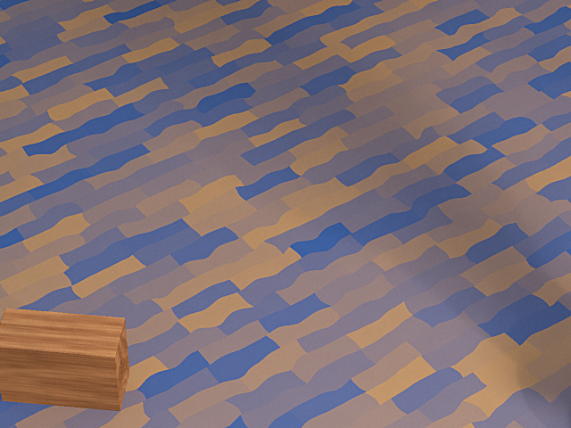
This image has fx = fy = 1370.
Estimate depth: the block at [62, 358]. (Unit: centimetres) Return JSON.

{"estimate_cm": 89.5}

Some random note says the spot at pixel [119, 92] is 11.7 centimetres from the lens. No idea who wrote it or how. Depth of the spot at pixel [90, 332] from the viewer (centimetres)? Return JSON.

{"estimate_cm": 90.4}

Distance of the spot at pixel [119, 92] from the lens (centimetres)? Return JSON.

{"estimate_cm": 119.2}

